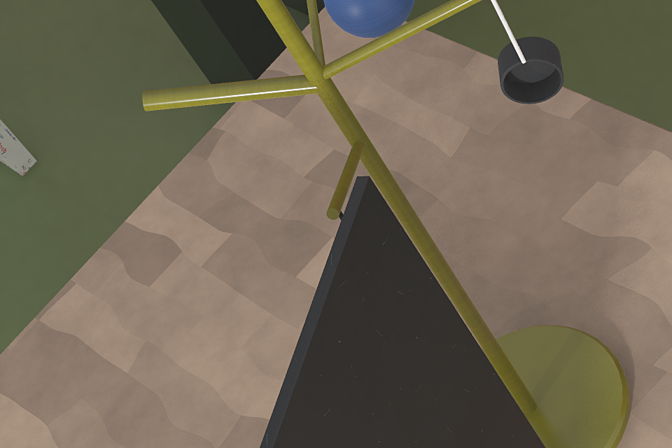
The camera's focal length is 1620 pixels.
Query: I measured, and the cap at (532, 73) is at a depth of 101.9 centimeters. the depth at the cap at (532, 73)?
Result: That's given as 101.9 centimeters.
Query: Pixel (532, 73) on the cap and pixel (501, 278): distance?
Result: It comes to 39.7 centimeters.
